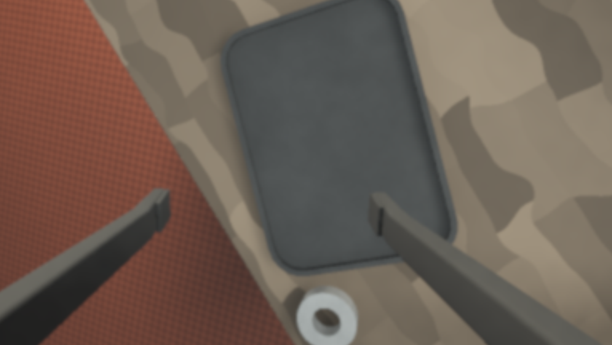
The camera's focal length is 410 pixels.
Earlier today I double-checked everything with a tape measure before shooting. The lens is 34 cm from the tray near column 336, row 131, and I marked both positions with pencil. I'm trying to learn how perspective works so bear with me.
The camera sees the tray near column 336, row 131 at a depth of 34 cm.
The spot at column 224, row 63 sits 34 cm from the camera.
